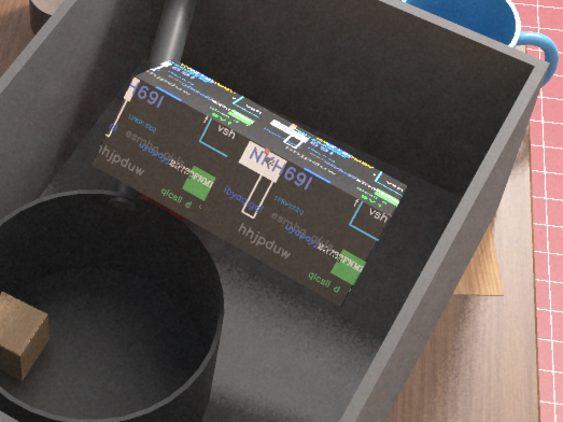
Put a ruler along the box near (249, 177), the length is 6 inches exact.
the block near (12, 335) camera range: 35 inches
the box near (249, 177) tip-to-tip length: 6 inches
